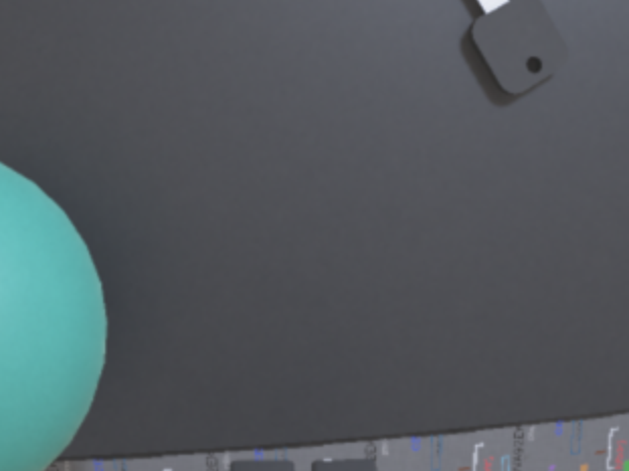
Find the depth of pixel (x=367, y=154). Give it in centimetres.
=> 18.1 cm
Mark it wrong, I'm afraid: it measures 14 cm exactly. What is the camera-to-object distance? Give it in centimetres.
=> 14 cm
